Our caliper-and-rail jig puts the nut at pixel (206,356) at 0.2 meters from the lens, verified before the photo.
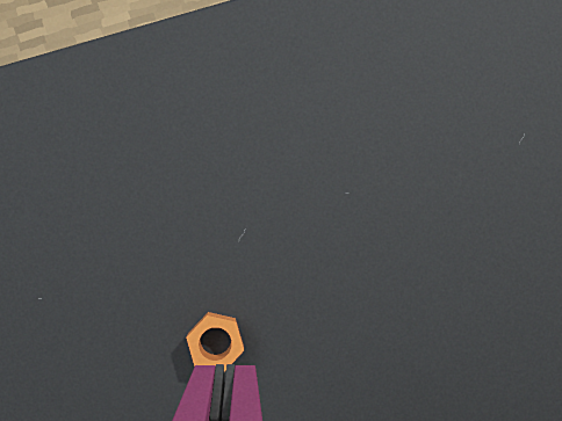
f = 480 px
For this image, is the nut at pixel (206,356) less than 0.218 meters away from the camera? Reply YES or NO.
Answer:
YES
